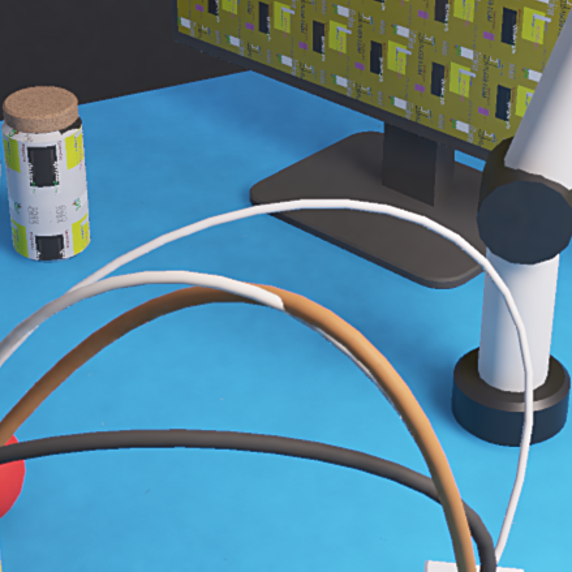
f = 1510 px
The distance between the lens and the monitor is 1138 mm.
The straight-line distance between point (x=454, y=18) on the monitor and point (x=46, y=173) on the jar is 328 mm.
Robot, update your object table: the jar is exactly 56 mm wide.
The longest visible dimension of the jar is 128 mm.
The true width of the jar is 56 mm.
